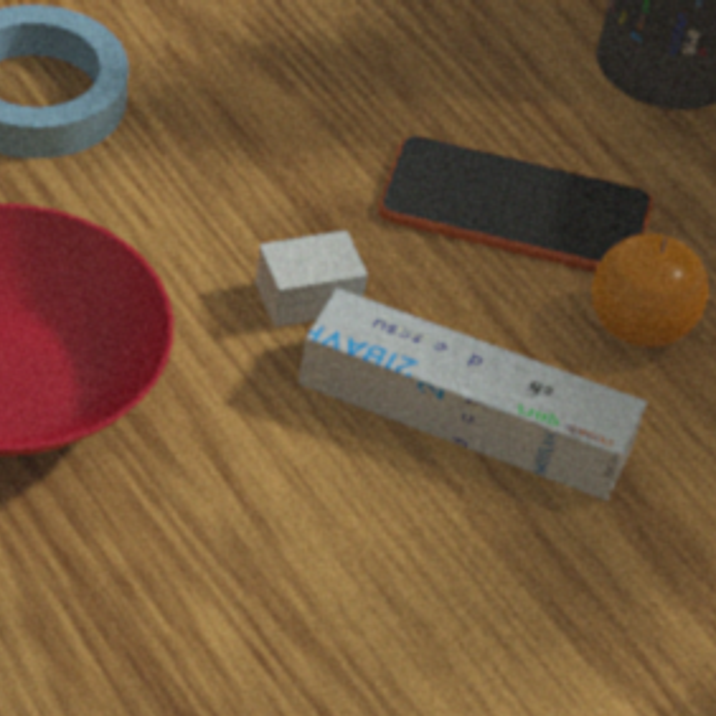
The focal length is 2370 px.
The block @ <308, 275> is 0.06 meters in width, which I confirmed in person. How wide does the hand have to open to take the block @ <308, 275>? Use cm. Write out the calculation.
True span: about 6.0 cm (your figure)
There's nothing to calculate: the width is 6.0 cm.
